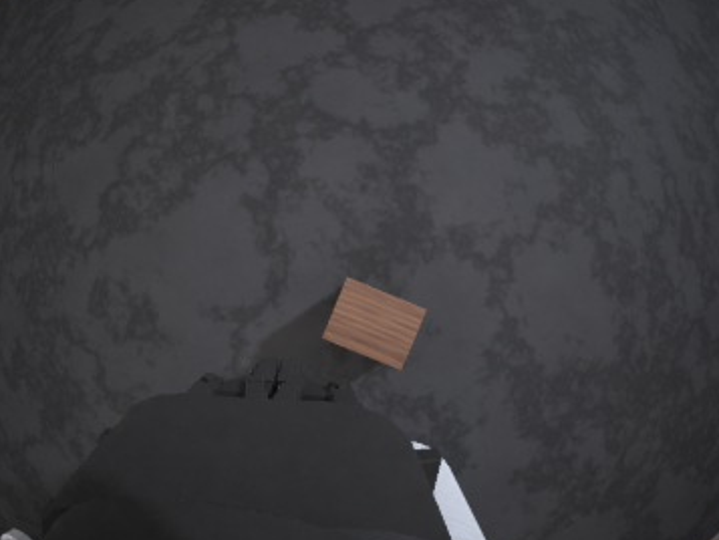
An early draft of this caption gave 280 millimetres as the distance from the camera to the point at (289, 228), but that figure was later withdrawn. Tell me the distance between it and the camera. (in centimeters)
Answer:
23.9
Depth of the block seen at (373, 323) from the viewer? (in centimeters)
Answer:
18.4
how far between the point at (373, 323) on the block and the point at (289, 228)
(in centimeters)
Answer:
9.5
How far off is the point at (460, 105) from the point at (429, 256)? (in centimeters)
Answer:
11.7
